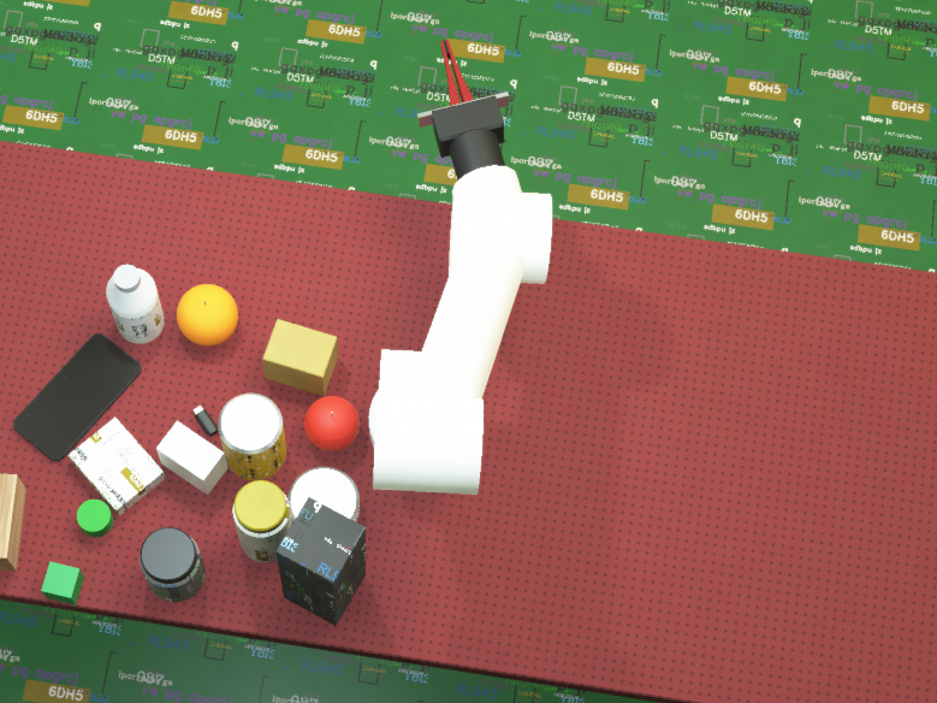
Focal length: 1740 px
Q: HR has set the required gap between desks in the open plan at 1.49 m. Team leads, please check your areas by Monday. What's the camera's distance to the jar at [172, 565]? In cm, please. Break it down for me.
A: Real size ≈ 6.6 cm
Edges: (145, 577), (198, 551)
Size in pixels = √((198 - 145)² + (577 - 551)²) = 59 px
Distance = focal length · real size / size in pixels = 1740 · 6.6 / 59 = 194.6 cm
